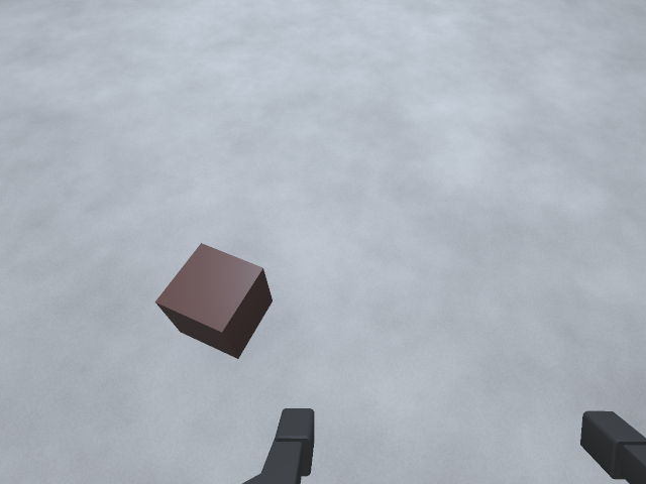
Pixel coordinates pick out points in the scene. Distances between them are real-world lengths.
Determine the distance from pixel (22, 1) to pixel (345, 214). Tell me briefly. The Euclidean distance from pixel (22, 1) to pixel (345, 214) measures 38.3 cm.
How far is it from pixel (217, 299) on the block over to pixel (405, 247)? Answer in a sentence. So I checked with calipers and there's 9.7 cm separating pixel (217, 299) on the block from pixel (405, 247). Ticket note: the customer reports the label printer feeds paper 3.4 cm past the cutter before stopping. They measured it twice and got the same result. A straight line from pixel (217, 299) on the block to pixel (405, 247) would be 9.7 cm long.
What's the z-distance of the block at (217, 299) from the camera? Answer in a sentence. The distance between the lens and the block at (217, 299) is 15.2 cm.
